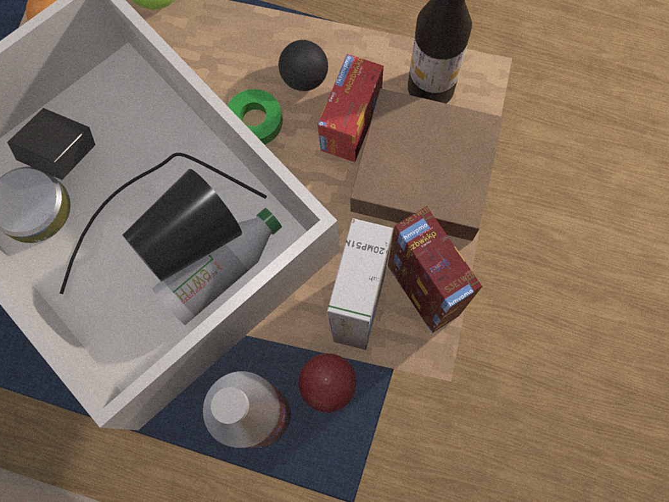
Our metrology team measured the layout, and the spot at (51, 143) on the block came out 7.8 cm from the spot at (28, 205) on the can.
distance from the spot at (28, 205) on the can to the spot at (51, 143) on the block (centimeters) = 7.8
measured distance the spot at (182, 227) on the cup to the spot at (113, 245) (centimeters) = 17.7
